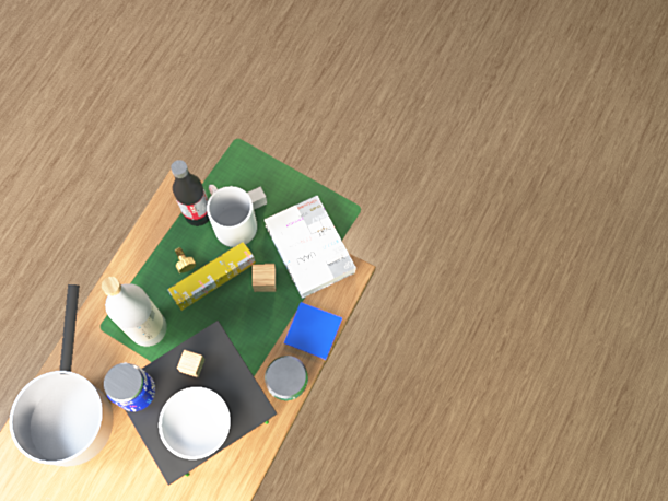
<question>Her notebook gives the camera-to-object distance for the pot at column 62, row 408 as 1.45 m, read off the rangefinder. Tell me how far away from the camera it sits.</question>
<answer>1.45 m.</answer>
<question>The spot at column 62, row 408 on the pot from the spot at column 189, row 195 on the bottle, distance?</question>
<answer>0.44 m.</answer>
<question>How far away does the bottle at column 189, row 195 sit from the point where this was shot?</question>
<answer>1.44 m.</answer>
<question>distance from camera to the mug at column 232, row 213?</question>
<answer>1.57 m.</answer>
